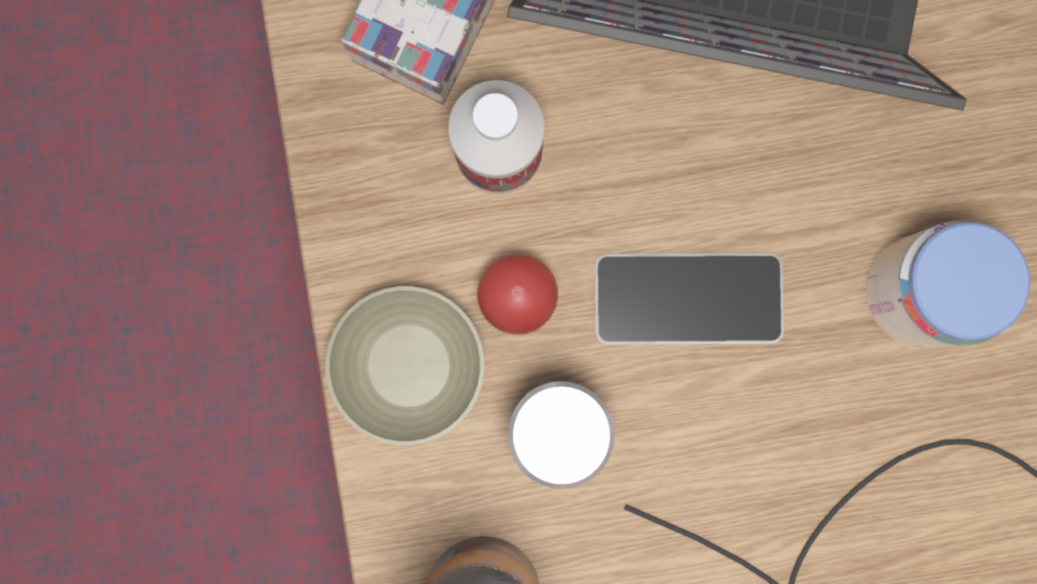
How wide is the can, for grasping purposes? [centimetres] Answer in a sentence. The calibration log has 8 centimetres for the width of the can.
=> That's given as 8 centimetres.
